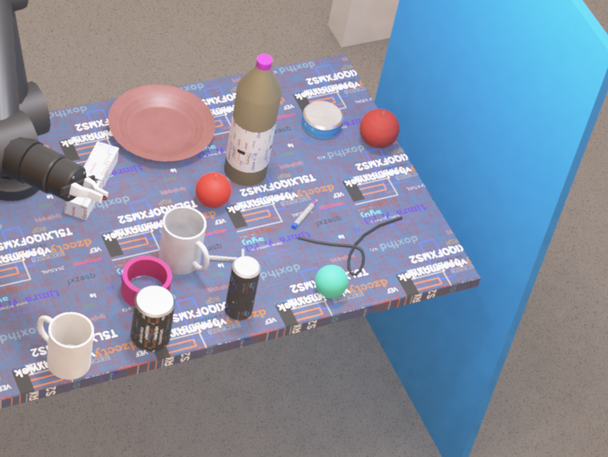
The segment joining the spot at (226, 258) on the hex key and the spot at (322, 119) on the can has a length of 43 cm.
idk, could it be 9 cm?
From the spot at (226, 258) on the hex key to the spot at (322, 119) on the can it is 43 cm.
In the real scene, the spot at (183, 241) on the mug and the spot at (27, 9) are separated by 182 cm, point to point.
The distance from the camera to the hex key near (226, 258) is 345 cm.
